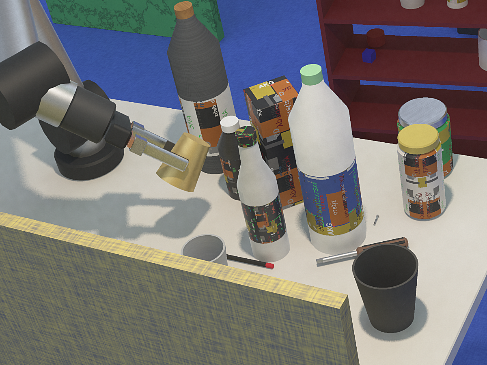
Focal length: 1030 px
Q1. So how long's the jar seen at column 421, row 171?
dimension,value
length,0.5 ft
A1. 0.5 ft

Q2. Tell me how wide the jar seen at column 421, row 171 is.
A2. ~0.2 ft

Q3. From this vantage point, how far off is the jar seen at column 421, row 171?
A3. ~5.1 ft

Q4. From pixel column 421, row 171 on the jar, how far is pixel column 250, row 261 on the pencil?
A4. ~1 ft

